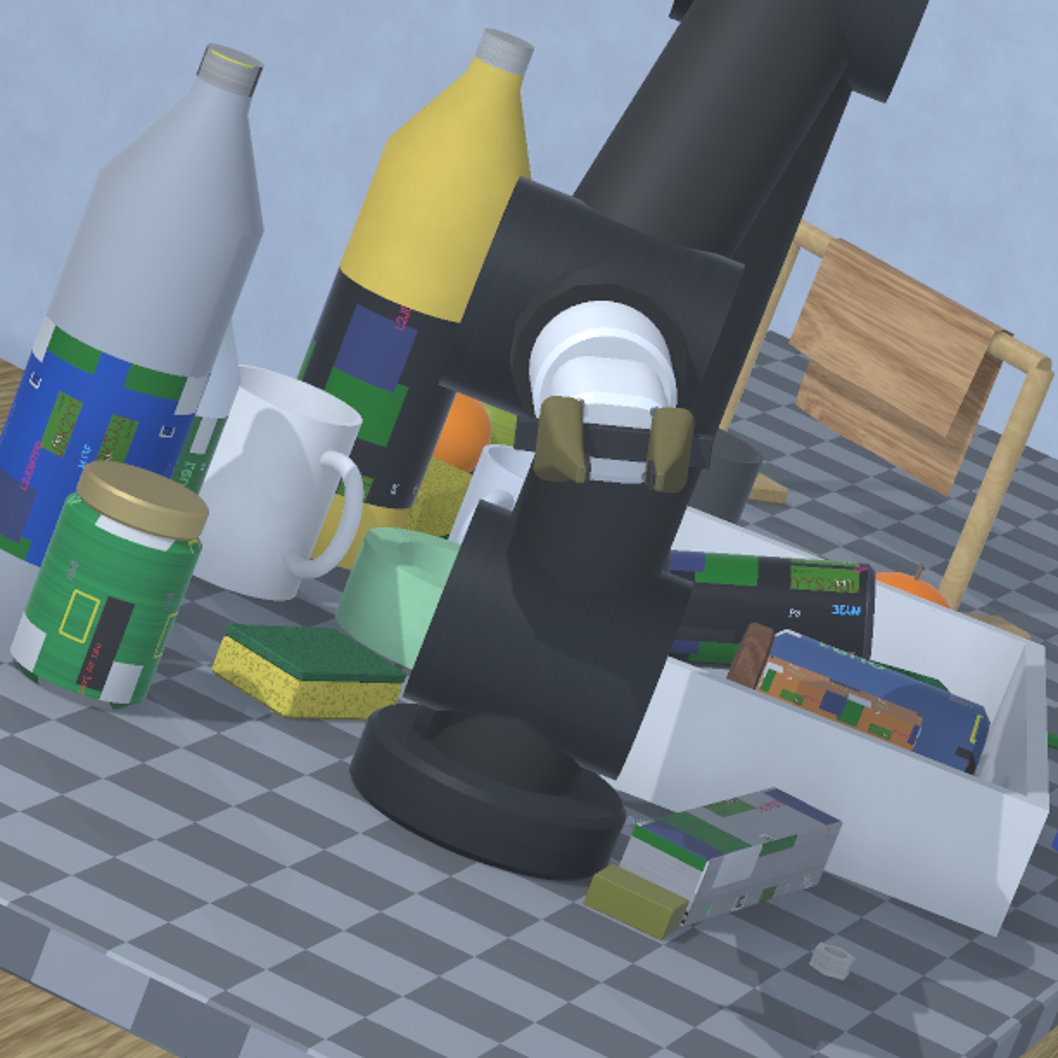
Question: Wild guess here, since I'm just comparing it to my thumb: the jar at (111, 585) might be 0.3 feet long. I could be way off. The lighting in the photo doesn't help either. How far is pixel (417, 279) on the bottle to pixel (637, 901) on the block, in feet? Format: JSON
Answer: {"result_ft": 1.8}

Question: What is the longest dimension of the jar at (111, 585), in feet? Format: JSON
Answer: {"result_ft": 0.4}

